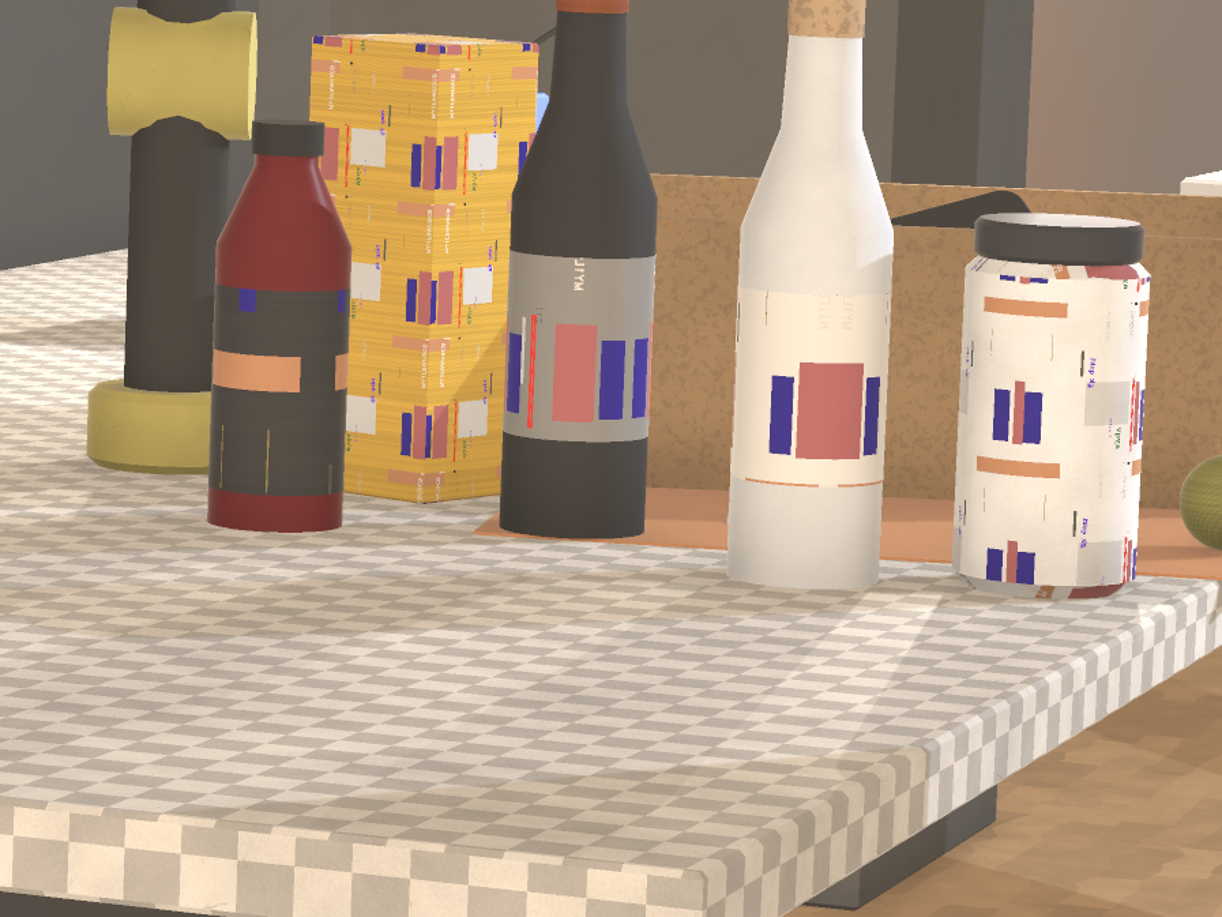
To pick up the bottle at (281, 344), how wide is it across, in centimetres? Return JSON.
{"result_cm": 5}
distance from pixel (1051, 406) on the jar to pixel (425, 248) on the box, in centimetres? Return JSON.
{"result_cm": 33}
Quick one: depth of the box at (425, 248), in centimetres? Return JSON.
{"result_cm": 243}
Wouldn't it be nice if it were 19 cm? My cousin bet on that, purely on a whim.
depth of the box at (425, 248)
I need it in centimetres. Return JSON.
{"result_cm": 243}
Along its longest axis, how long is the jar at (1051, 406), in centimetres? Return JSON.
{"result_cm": 15}
